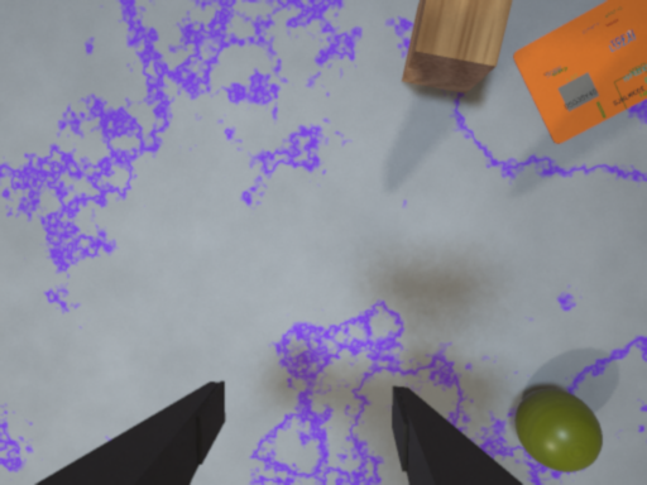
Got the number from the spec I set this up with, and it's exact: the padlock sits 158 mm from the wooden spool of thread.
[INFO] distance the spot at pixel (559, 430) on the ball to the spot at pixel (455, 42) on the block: 187 mm
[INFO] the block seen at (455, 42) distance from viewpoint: 168 mm
